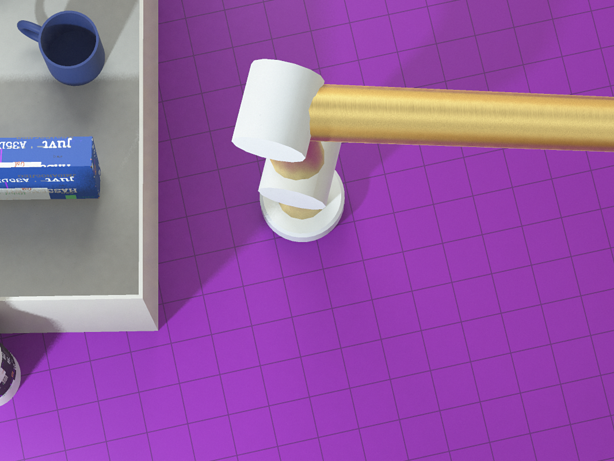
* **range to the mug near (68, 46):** 8.4 feet.
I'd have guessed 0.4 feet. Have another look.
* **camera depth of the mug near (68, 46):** 8.4 feet.
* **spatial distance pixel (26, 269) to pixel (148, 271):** 0.7 feet.
